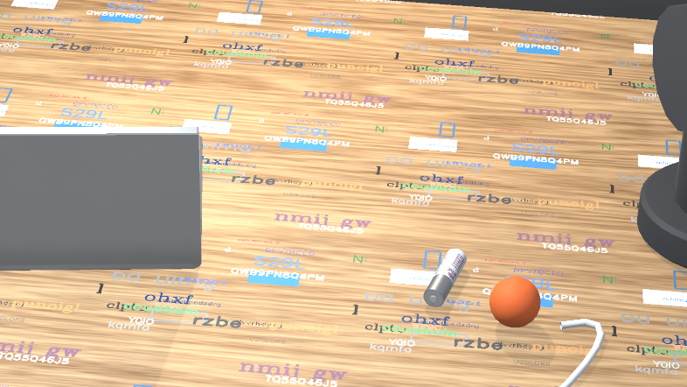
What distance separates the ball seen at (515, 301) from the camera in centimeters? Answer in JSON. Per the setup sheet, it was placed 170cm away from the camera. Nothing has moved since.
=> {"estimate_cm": 170}
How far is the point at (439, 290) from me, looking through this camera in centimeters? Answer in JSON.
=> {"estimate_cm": 174}
